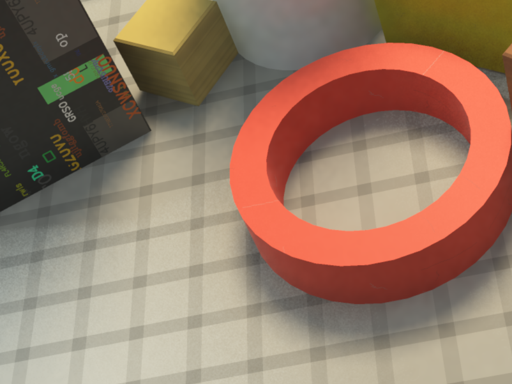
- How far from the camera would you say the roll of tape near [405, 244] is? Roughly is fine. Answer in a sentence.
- The depth is 36 centimeters.
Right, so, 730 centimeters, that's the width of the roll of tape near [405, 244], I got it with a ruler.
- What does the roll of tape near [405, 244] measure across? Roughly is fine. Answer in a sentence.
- Roughly 10 centimeters. The 730 centimeters figure must have the wrong number or unit.
